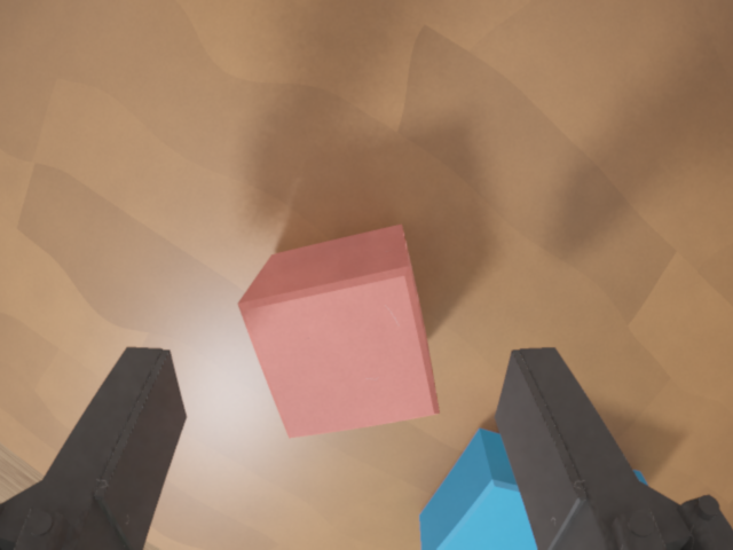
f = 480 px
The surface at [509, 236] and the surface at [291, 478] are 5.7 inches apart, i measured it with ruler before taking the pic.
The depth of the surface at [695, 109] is 5.7 inches.
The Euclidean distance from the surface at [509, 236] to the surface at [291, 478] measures 5.7 inches.
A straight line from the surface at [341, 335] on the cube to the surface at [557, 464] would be 2.5 inches long.
